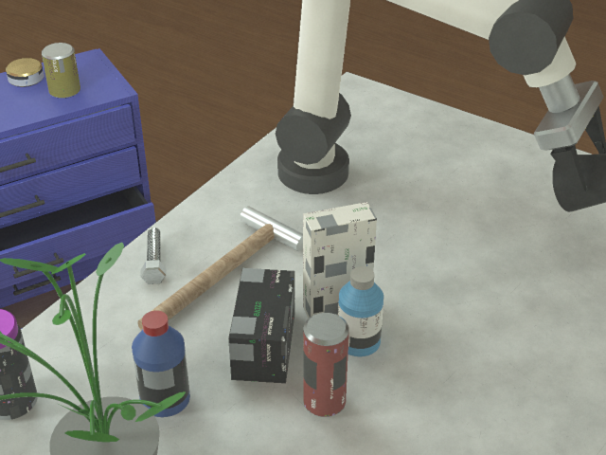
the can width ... 5 centimeters
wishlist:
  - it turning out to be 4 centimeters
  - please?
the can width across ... 5 centimeters
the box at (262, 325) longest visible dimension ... 15 centimeters
